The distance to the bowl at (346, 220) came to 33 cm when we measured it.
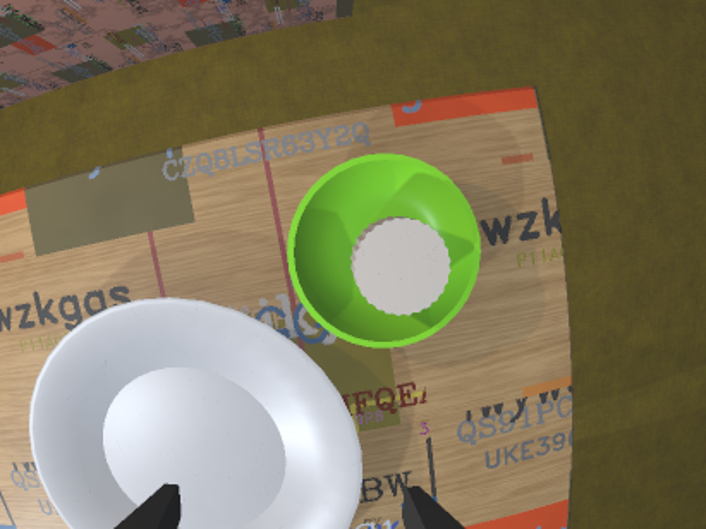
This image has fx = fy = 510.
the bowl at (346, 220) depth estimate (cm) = 33
